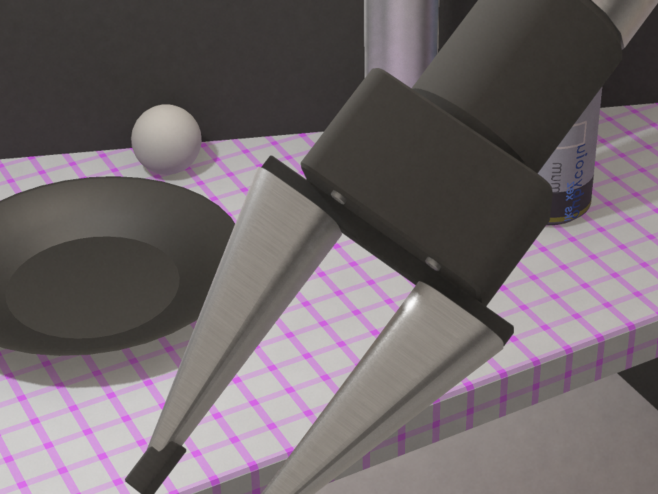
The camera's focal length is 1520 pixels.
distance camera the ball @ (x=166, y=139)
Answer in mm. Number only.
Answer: 913
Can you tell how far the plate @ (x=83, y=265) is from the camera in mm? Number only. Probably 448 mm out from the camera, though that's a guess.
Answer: 856
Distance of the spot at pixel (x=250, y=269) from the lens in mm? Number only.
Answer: 446
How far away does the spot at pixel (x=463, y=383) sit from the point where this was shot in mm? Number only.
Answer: 772
